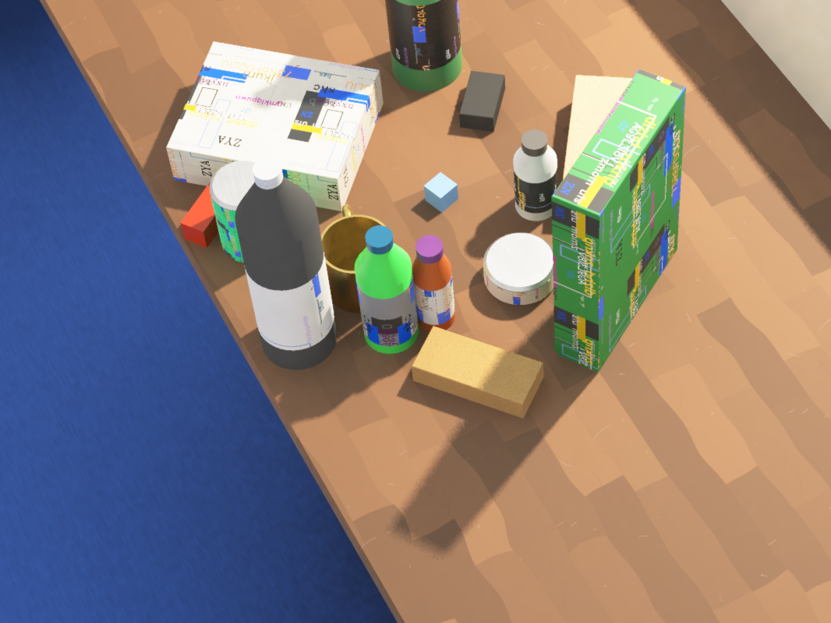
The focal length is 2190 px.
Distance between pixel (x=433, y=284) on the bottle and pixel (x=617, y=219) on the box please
0.25m
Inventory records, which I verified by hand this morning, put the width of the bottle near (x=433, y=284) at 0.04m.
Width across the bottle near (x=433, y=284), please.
0.04m
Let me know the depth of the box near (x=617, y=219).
2.19m
